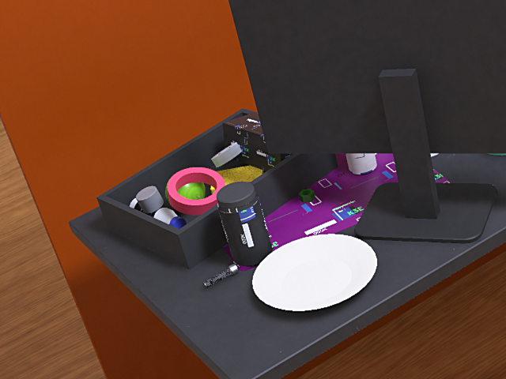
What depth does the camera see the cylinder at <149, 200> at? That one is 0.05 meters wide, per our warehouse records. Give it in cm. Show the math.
Physical size ≈ 5.0 cm (as stated)
Opposite edges: (139, 205), (159, 194)
Size in the image = √((159 - 139)² + (205 - 194)²) = 23 px
Focal length ≈ 1010 px
Distance = focal length · physical size / size in the image = 1010 · 5.0 / 23 = 219.6 cm
